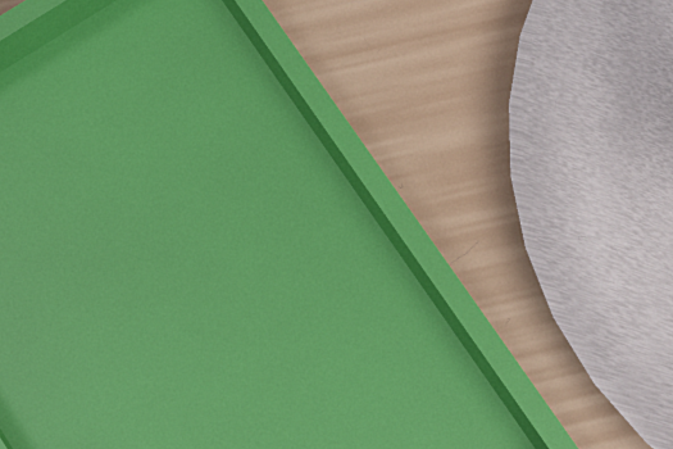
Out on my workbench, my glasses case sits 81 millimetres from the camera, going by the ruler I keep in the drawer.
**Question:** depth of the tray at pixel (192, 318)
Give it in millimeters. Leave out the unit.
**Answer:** 505

